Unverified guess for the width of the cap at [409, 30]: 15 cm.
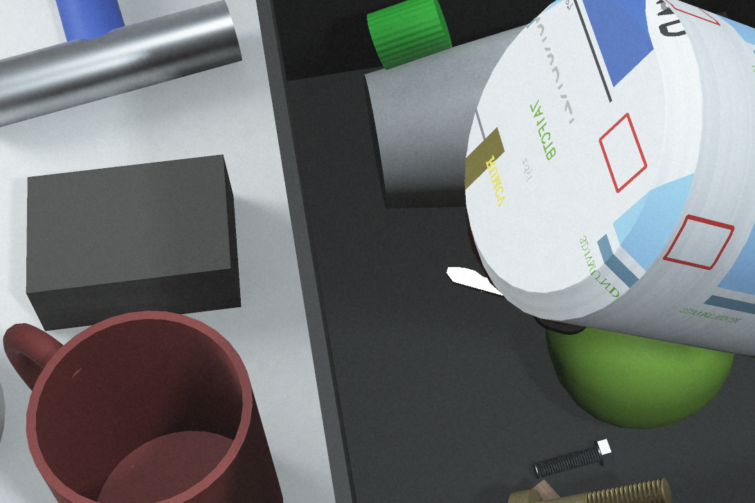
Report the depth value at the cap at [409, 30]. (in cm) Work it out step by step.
Physical size ≈ 2.8 cm
Edges: (373, 43), (444, 18)
Size in the image = √((444 - 373)² + (43 - 18)²) = 75 px
Focal length ≈ 1600 px
Distance from the camera = focal length · physical size / size in the image = 1600 · 2.8 / 75 = 59.7 cm
